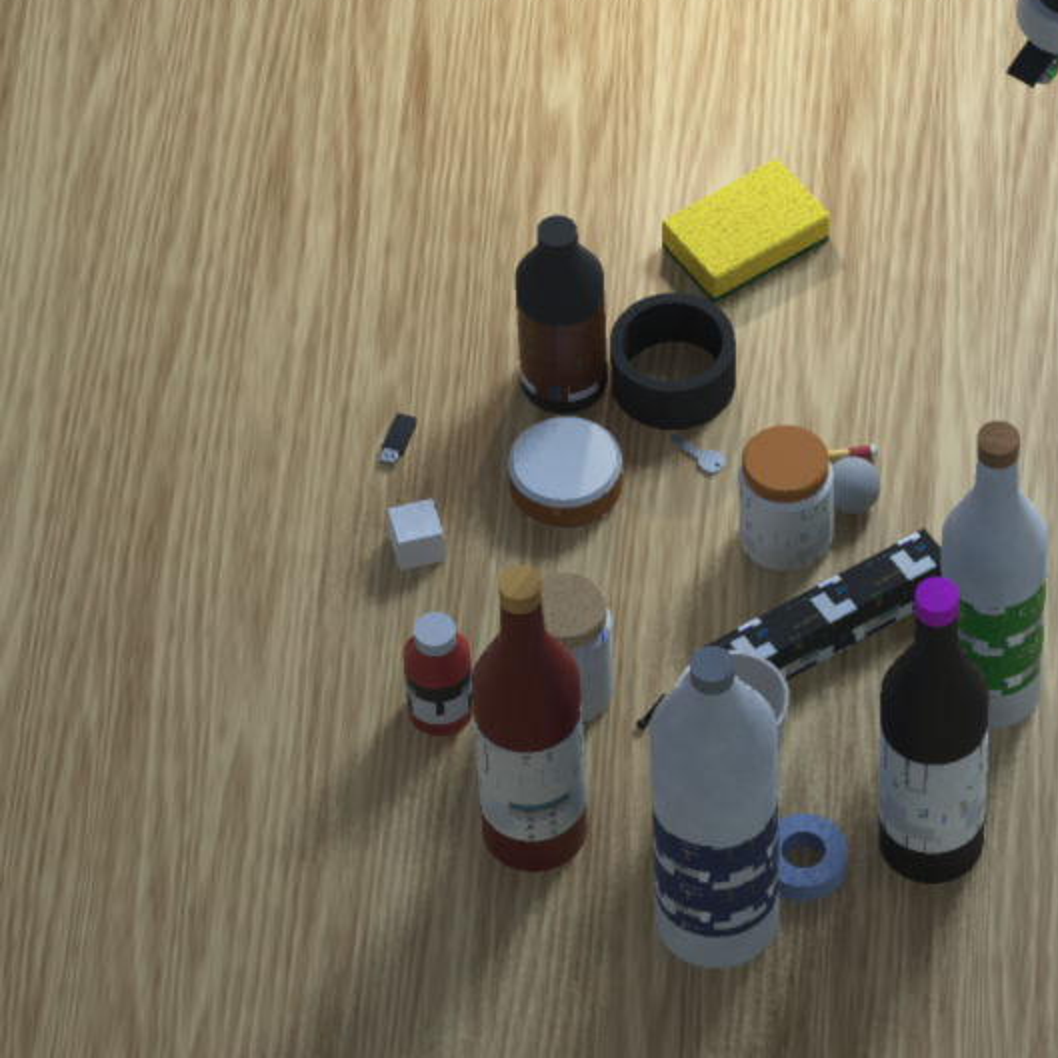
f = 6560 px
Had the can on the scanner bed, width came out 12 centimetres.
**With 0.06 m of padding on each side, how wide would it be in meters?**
0.24

